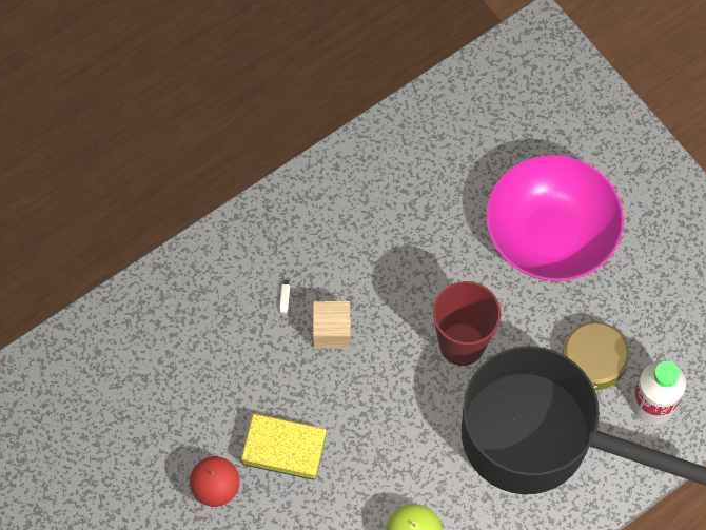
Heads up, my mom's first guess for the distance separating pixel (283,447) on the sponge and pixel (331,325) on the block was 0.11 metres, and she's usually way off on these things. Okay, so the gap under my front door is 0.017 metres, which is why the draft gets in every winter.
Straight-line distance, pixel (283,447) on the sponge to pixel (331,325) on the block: 0.17 metres.
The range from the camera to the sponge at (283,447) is 2.47 metres.
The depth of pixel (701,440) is 2.51 metres.
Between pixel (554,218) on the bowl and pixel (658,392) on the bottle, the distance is 0.31 metres.
